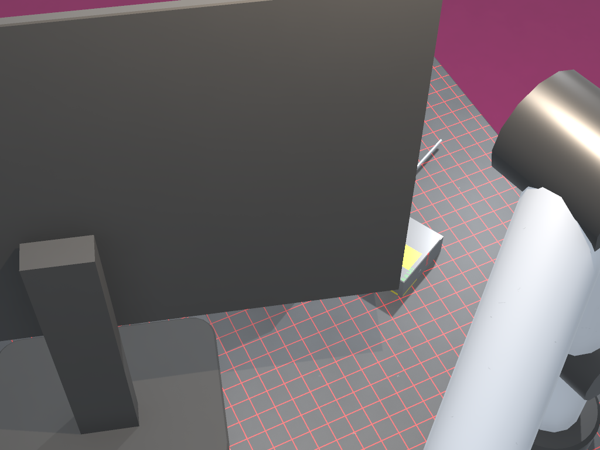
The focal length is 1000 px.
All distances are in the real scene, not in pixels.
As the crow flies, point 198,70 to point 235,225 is 17 cm.
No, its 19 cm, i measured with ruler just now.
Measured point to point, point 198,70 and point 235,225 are 19 cm apart.
